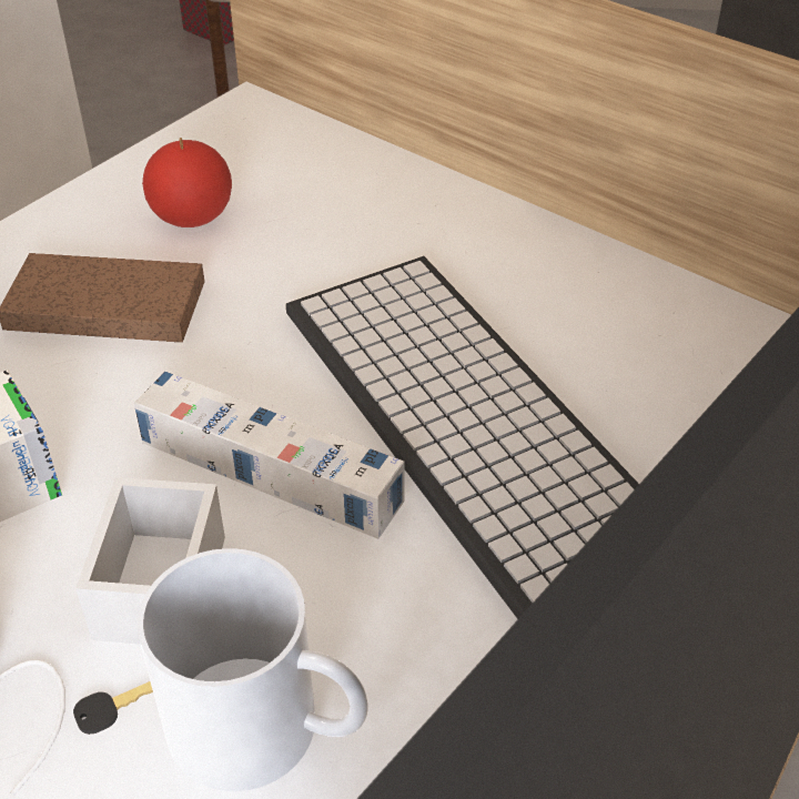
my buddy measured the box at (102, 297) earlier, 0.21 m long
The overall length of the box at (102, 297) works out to 0.21 m.
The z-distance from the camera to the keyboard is 1.143 m.
